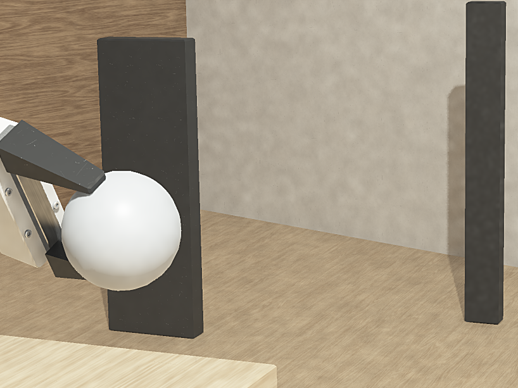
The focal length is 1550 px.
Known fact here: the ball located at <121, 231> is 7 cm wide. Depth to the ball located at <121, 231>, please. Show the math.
Physical span ~ 7.0 cm (given)
Edge pixels: (71, 263), (172, 199)
Span in the image = sqrt((172 - 71)**2 + (263 - 199)**2) = 120 px
Distance from the camera = focal length * physical span / span in the image = 1550 * 7.0 / 120 = 90.4 cm
